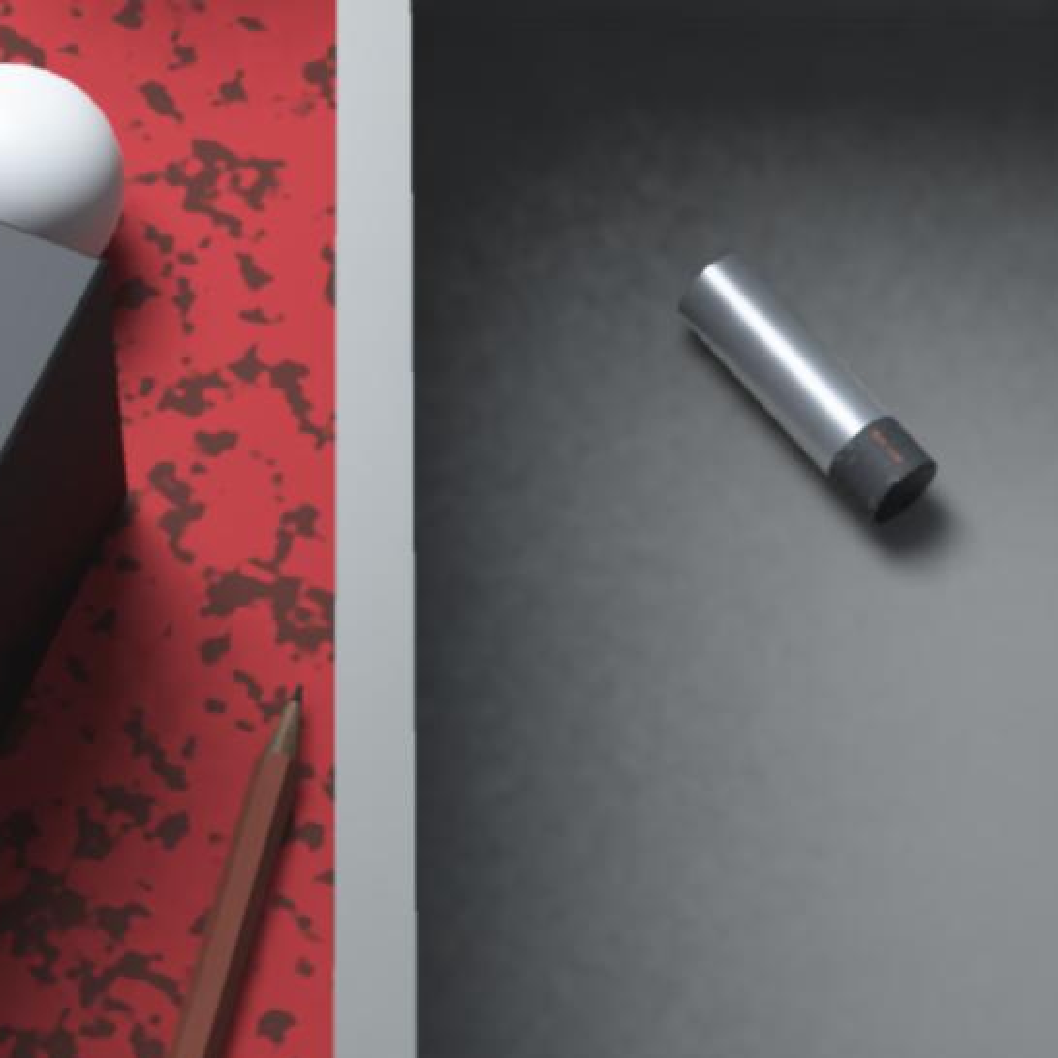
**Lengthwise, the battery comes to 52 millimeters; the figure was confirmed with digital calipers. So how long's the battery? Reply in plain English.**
The stated value is 52 millimeters.

